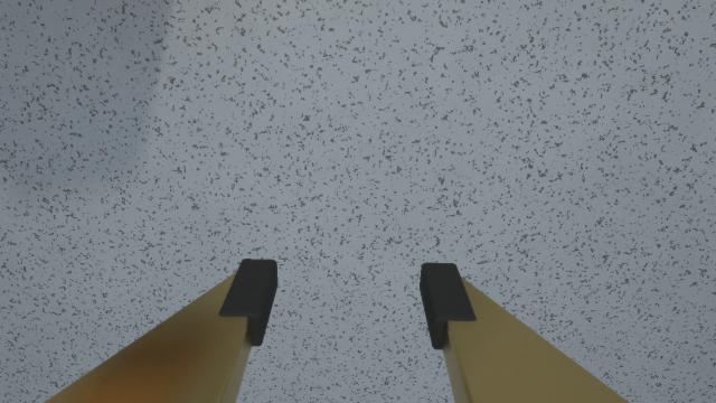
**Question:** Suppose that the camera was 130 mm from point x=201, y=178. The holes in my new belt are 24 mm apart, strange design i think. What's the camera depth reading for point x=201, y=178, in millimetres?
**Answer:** 130 mm

